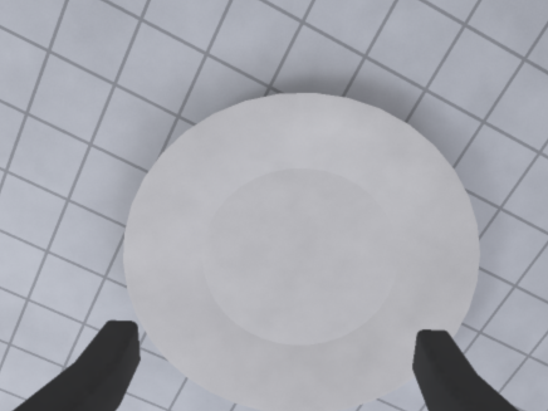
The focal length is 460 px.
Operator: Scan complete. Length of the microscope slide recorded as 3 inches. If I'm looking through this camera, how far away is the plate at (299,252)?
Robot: About 12 inches
